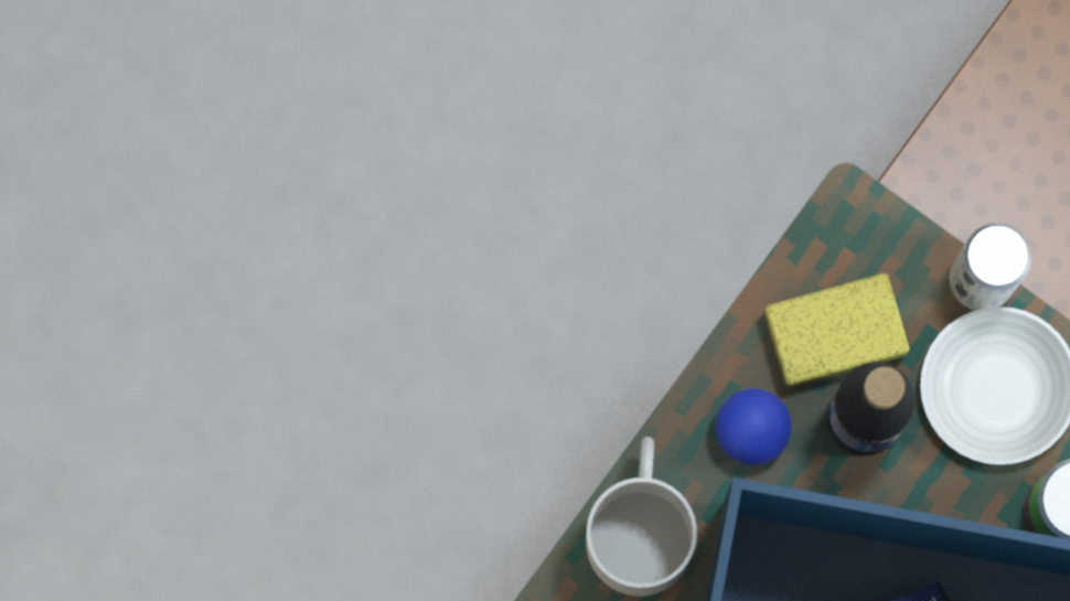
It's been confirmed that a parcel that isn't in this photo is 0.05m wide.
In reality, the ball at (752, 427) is 0.06m wide.
